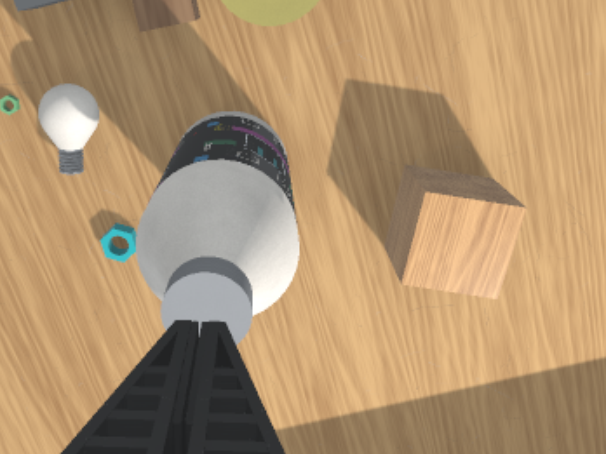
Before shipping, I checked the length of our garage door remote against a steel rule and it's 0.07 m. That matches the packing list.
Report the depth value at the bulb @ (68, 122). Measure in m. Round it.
0.33 m
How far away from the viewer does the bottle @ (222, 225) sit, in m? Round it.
0.24 m
